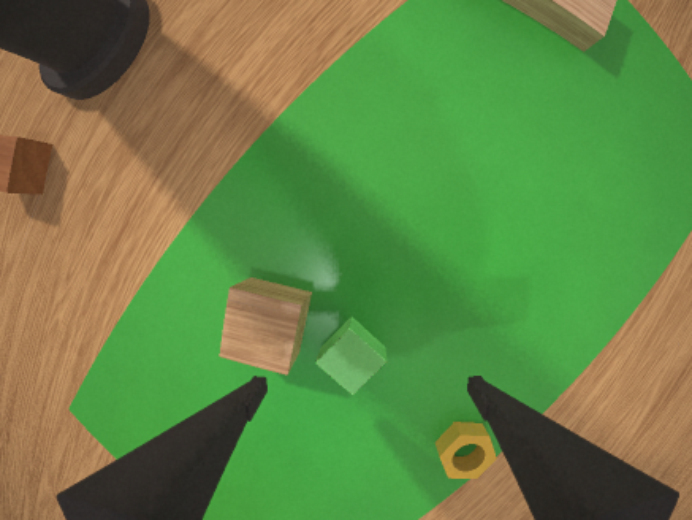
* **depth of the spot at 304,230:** 210 mm
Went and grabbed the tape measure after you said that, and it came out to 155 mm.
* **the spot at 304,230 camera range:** 155 mm
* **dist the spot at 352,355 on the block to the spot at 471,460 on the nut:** 81 mm
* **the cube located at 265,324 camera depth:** 132 mm
